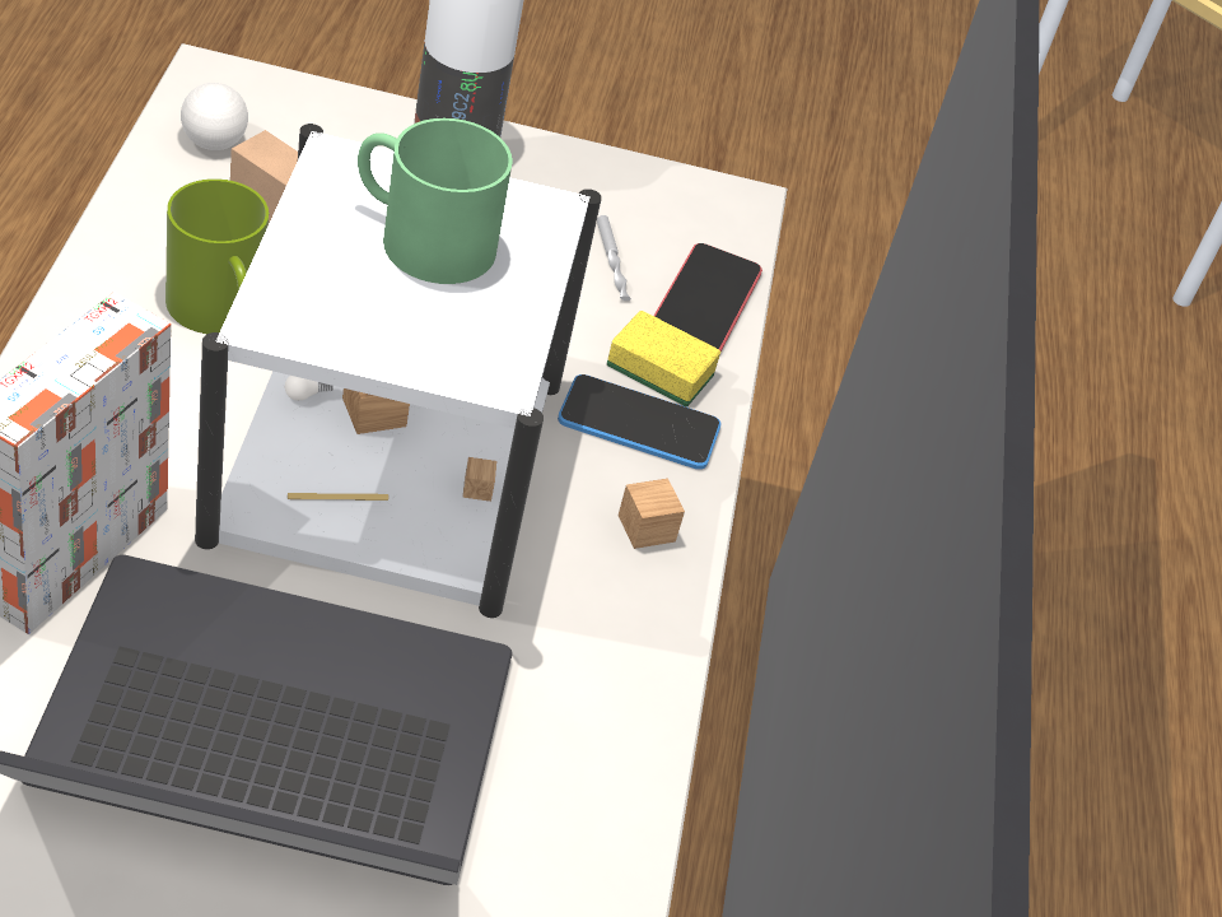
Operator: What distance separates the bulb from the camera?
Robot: Approximately 1.71 m
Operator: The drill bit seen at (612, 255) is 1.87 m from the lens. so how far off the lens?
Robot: 1.87 m
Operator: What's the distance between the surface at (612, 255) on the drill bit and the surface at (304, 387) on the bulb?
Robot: Approximately 0.37 m
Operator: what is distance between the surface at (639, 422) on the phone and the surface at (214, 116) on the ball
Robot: Approximately 0.51 m
